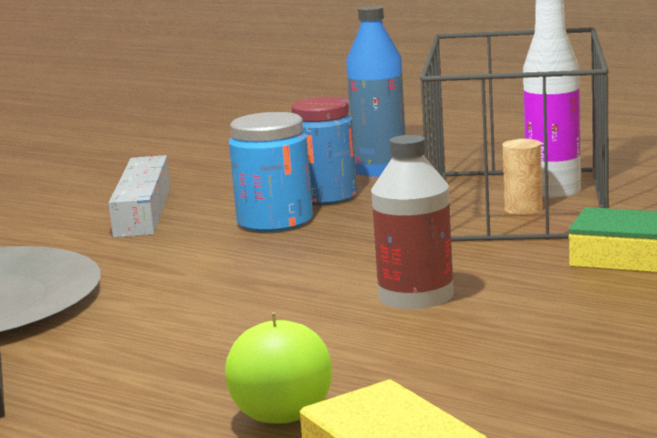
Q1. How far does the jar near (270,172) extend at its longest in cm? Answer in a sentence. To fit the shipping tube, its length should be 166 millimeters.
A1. Along its longest axis, the jar near (270,172) measures 12.8 centimetres.

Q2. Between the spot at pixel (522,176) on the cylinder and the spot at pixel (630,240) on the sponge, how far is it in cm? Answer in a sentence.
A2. A string stretched from the spot at pixel (630,240) on the sponge to the spot at pixel (522,176) on the cylinder would measure 20.5 centimetres.

